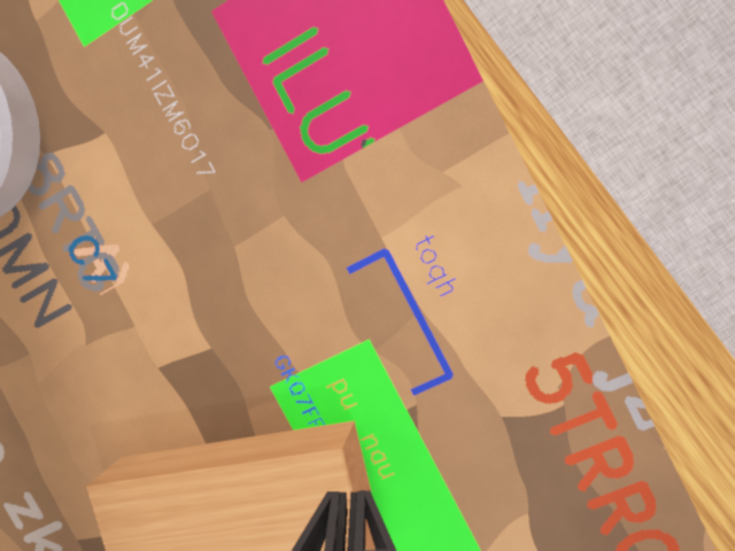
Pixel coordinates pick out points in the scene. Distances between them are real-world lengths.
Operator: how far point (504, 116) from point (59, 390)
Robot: 24.6 centimeters
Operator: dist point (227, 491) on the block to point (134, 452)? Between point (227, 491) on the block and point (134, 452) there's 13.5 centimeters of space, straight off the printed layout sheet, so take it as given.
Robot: 13.5 centimeters
